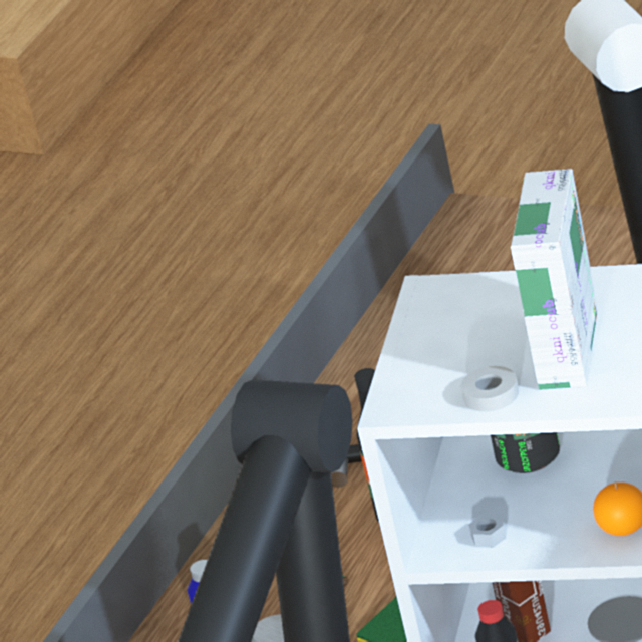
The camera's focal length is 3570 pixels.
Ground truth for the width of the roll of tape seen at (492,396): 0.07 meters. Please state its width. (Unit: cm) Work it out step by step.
True size = 7.0 cm (as stated)
So the width is 7.0 cm.
